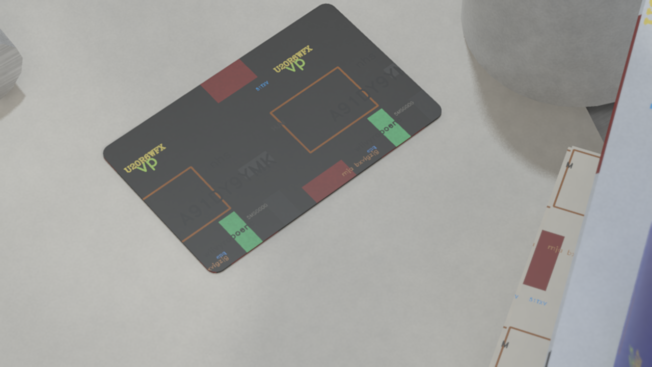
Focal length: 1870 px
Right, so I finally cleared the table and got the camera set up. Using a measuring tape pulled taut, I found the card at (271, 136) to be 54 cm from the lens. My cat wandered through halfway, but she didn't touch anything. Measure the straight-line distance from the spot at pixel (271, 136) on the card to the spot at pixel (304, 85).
2 cm.
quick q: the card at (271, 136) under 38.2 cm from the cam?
No.
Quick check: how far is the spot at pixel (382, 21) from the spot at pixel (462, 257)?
8.5 cm.
